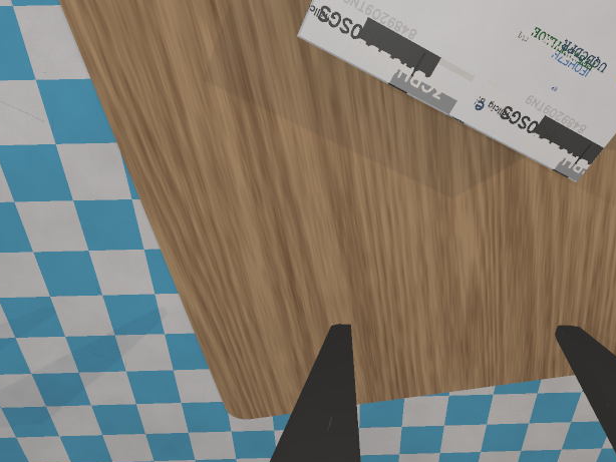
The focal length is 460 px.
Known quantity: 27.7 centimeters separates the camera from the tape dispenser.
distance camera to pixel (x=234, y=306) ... 32.8 centimeters
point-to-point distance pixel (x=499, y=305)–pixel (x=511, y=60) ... 18.6 centimeters
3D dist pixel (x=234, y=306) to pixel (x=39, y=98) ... 17.2 centimeters
